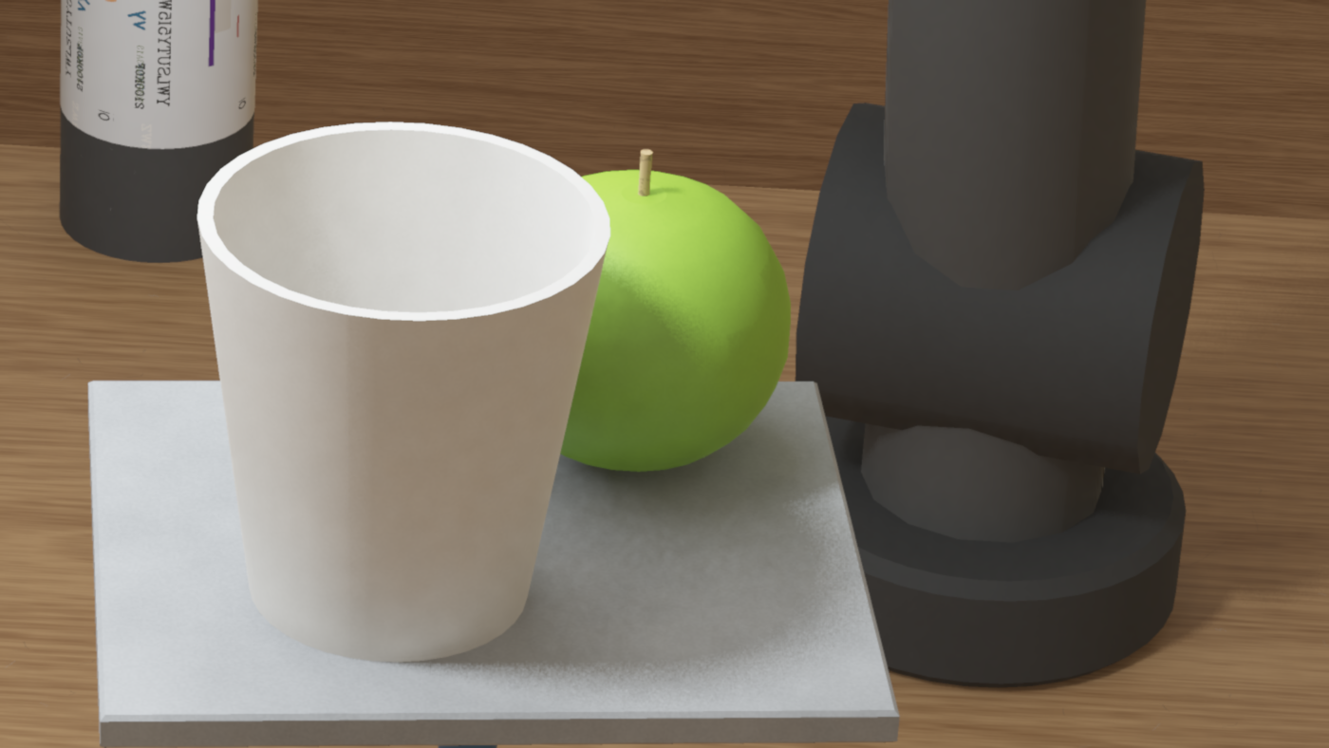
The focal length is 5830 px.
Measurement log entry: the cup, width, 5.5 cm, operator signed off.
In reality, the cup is 5.5 cm wide.
